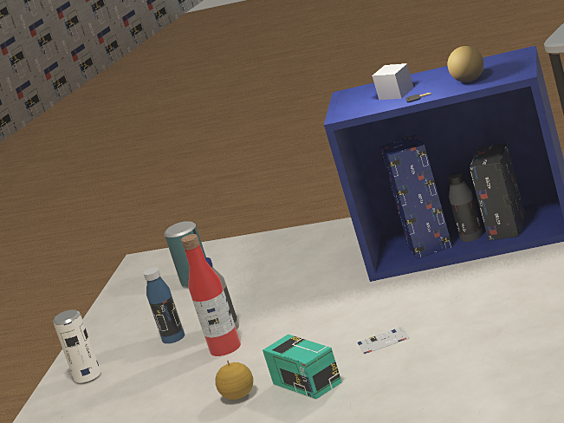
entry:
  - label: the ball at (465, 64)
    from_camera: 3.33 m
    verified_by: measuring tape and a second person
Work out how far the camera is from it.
3.33 m
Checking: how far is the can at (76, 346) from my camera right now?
3.4 m
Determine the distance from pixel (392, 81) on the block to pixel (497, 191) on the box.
0.28 m
